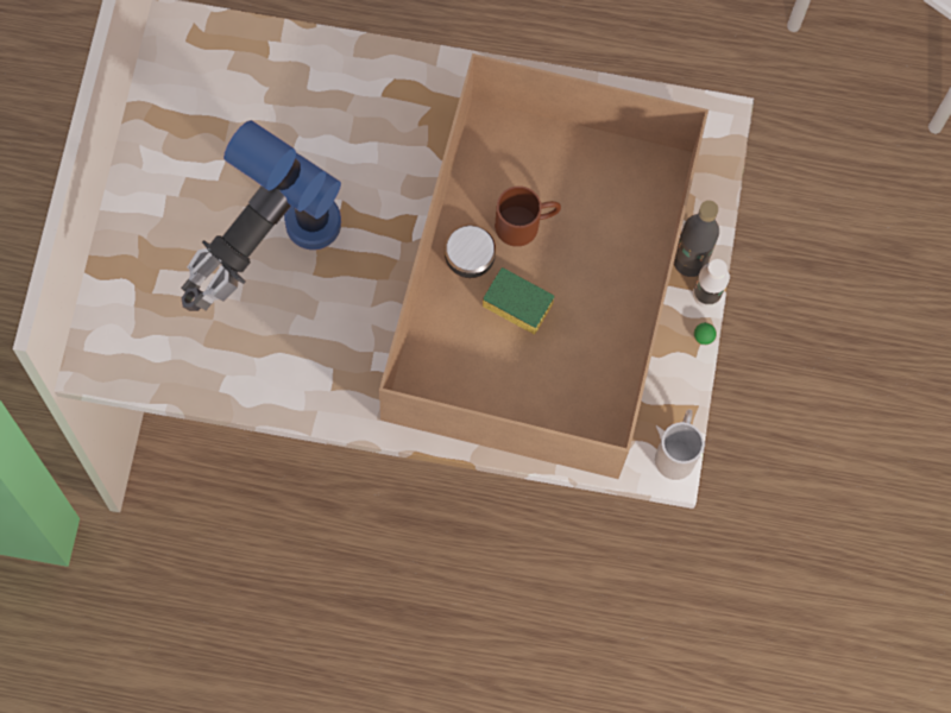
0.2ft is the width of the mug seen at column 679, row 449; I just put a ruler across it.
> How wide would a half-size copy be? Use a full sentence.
It works out to 0.1ft.
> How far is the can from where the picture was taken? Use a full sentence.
The can is at a depth of 10.1ft.
